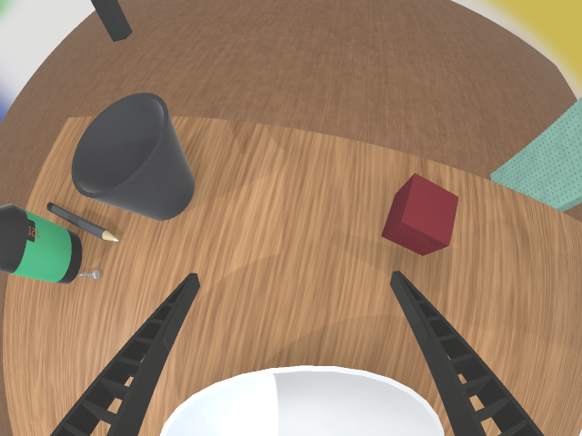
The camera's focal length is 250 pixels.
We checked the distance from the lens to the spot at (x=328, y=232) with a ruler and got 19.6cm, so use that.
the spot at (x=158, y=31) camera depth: 194.9cm
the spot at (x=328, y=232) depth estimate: 19.6cm
